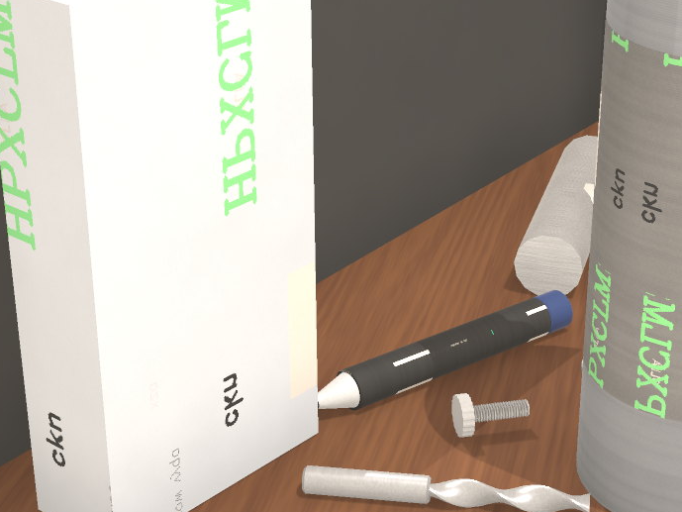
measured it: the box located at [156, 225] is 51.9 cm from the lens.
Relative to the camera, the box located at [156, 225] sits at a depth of 51.9 cm.
